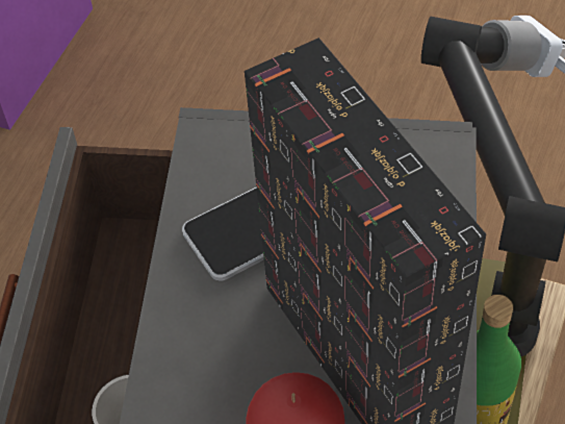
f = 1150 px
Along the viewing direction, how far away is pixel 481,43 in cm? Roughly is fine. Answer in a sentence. The range from the camera to pixel 481,43 is 139 centimetres.
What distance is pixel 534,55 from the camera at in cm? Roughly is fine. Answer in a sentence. The range from the camera to pixel 534,55 is 143 centimetres.
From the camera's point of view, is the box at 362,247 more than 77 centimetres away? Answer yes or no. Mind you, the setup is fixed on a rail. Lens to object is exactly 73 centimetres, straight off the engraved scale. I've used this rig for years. No.
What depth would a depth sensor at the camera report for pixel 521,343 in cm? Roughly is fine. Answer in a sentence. Along the camera's viewing axis, pixel 521,343 is 146 centimetres out.
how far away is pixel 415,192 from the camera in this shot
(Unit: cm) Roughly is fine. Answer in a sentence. The depth of pixel 415,192 is 72 centimetres.
